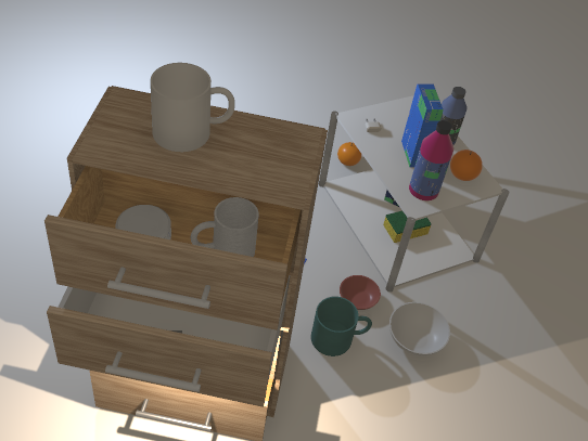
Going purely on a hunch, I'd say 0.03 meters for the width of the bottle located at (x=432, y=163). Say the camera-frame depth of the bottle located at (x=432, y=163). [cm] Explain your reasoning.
True size: about 6.8 cm
Edge pixels: (417, 155), (448, 165)
Size in pixels = sqrt((448 - 417)^2 + (165 - 155)^2) = 33 px
Focal length: about 770 px
Distance from the camera = focal length * true size / size in pixels = 770 * 6.8 / 33 = 158.7 cm
